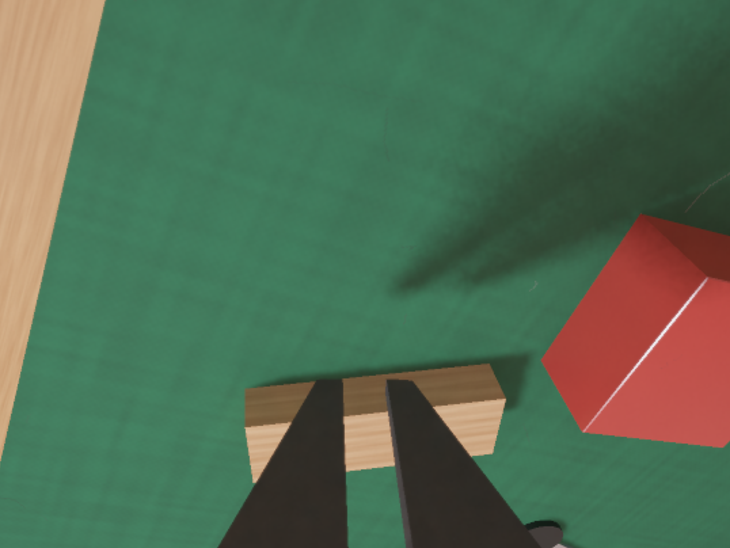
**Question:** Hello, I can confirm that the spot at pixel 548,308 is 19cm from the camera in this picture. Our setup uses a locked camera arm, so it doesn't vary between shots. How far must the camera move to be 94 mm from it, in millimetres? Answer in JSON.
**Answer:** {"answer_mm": 96}

